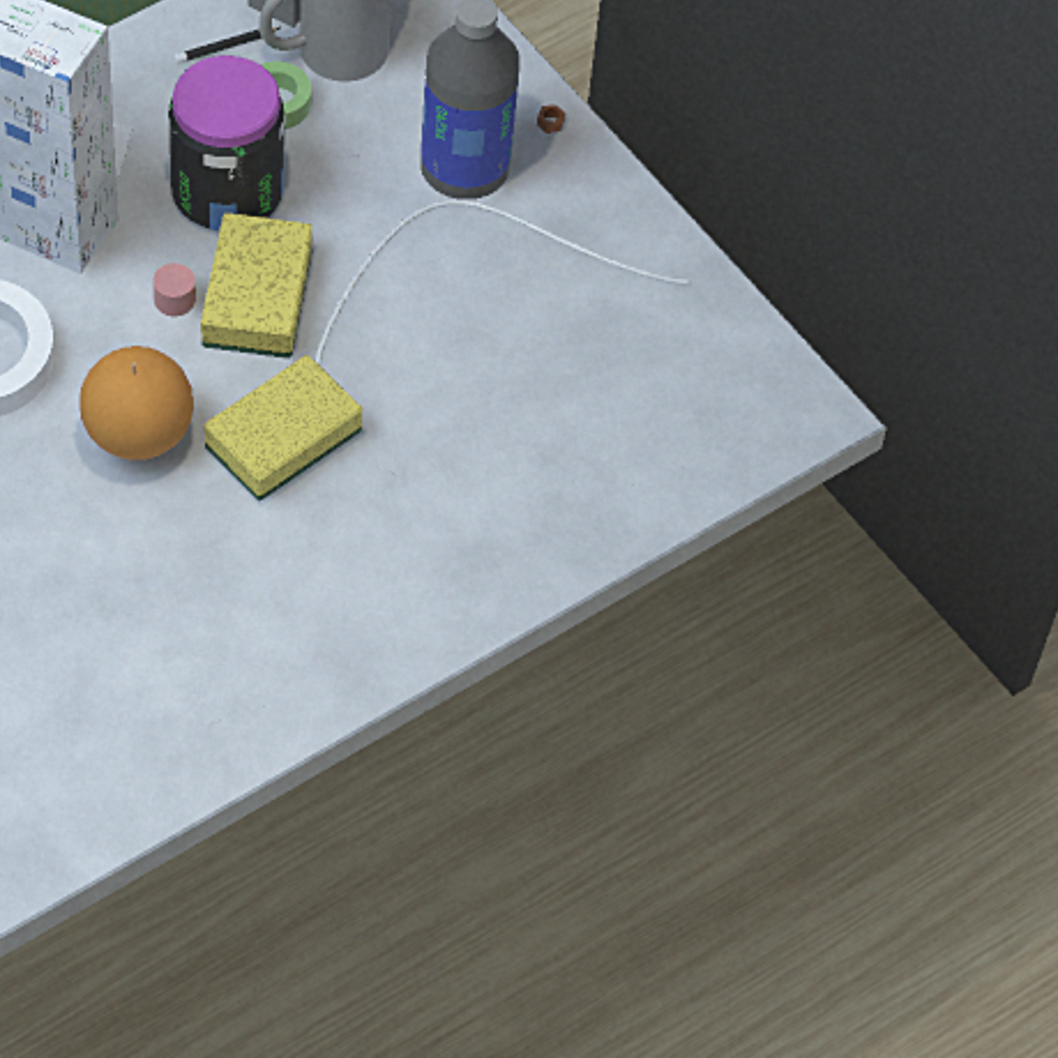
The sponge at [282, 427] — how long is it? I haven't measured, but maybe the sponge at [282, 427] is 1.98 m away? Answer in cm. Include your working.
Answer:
Depth: about 246.1 cm
Edge pixels: (225, 467), (340, 387)
Size in the image = sqrt((340 - 225)^2 + (467 - 387)^2) = 140 px
Focal length: about 3450 px
Physical size = depth * size in the image / focal length = 246.1 * 140 / 3450 = 10.0 cm
